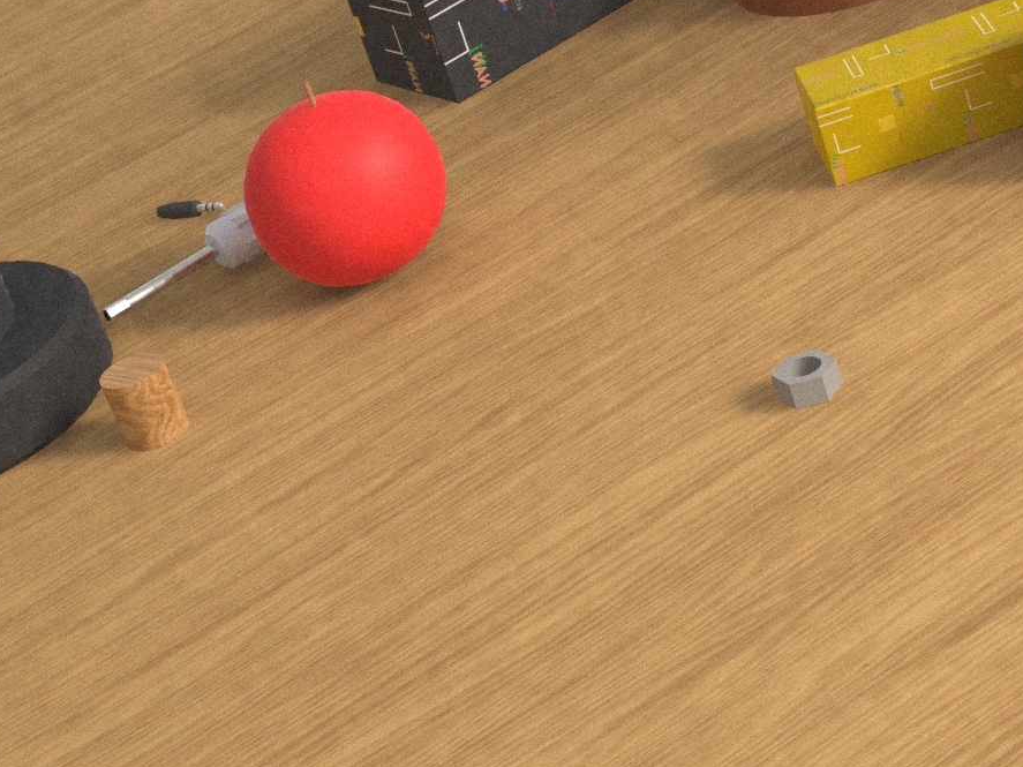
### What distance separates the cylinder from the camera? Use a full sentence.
Measured from the camera, the cylinder is 1065 mm away.

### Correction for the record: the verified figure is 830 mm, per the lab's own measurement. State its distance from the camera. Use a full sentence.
The camera is separated from the cylinder by 830 mm.

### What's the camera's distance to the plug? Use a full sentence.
The plug sits 978 mm from the camera.

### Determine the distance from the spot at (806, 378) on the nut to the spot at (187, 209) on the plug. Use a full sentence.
Measured in 3D, the distance from the spot at (806, 378) on the nut to the spot at (187, 209) on the plug is 309 mm.

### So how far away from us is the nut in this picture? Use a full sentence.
The camera sees the nut at a depth of 732 mm.

